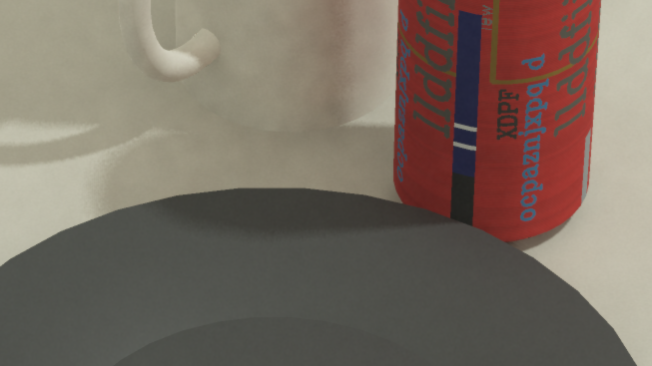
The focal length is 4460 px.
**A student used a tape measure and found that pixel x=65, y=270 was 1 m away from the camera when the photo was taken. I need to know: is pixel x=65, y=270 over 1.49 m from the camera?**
nope

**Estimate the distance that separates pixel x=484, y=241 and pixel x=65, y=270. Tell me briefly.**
It comes to 0.09 m.

